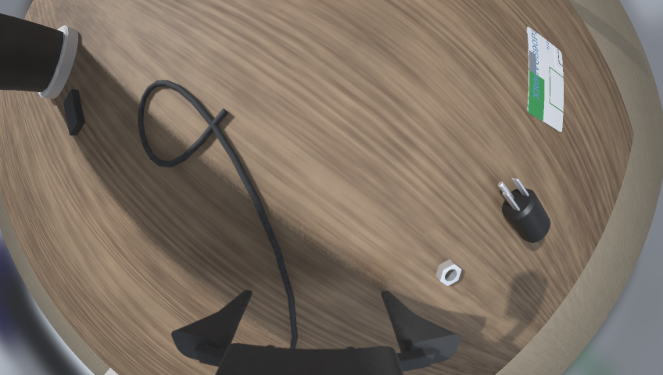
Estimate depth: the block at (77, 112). The block at (77, 112) sits about 12.4 centimeters away.
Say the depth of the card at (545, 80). I'd say 13.1 centimeters.
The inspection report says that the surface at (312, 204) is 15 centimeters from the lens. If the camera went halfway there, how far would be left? That would be 7.5 centimeters.
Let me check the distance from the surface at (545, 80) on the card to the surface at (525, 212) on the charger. It comes to 12.6 centimeters.
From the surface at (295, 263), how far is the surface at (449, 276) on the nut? 11.6 centimeters
